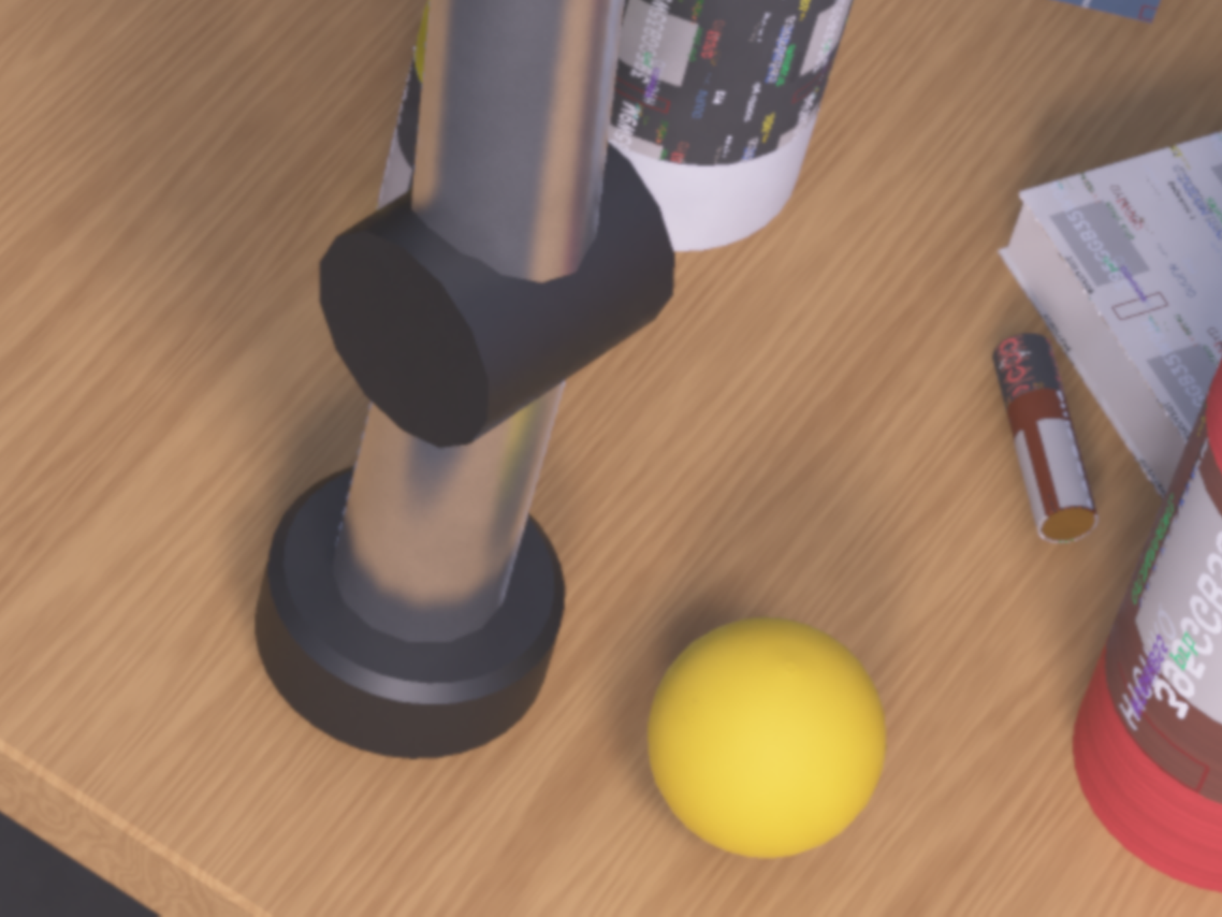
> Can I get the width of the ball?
approximately 0.07m
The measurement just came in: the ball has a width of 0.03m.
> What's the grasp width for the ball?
0.03m
